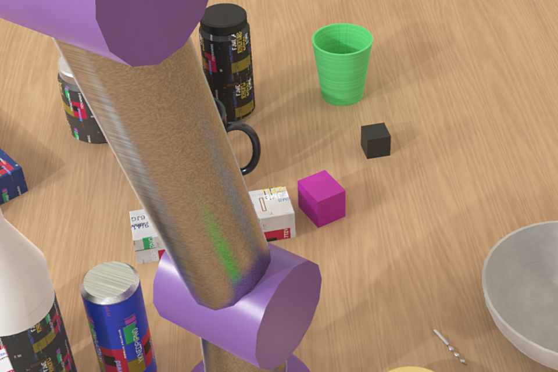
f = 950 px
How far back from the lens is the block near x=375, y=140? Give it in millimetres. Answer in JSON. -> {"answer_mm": 1154}
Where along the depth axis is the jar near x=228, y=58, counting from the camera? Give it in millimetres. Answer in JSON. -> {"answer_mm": 1174}
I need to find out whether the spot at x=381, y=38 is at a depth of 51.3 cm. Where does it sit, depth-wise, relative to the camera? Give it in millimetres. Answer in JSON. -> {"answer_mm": 1385}
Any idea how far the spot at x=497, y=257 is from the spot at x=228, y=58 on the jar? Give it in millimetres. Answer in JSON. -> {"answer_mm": 425}
